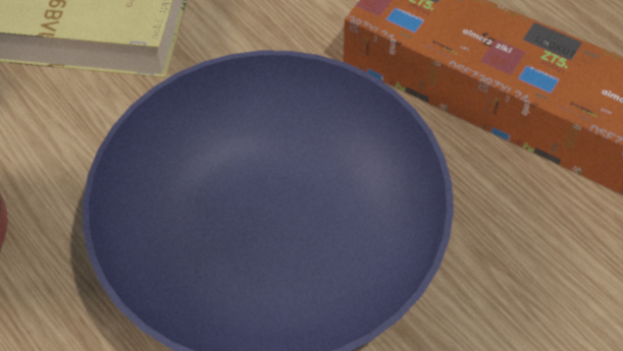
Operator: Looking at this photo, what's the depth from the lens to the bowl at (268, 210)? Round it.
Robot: 0.47 m, roughly.
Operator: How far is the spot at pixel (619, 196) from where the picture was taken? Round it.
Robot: Somewhere near 0.48 m.
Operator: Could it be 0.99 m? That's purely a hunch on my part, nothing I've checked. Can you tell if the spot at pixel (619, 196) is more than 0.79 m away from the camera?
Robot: Nope.
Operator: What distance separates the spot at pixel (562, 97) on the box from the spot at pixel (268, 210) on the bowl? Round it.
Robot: approx 0.15 m
